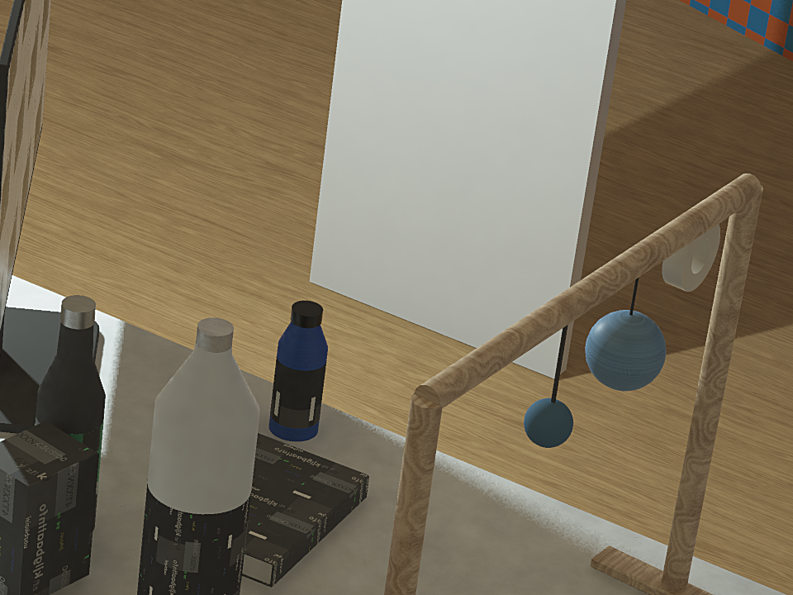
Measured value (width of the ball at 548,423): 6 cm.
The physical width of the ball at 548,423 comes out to 6 cm.
